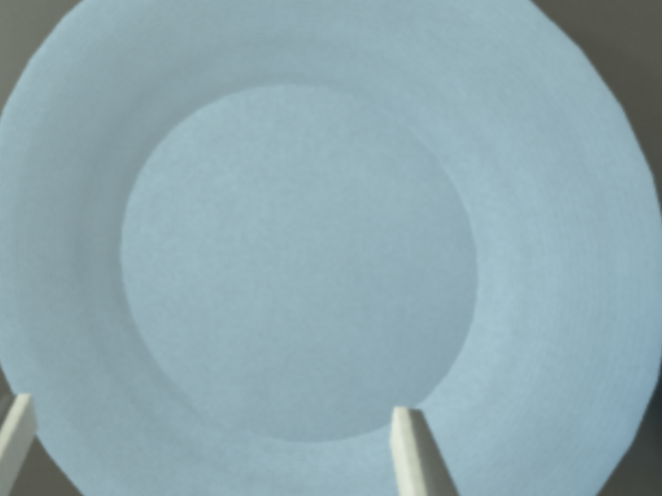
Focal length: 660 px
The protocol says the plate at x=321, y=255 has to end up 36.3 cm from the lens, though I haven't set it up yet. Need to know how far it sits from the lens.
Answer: 17.4 cm
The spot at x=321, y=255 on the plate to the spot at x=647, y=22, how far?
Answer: 9.3 cm
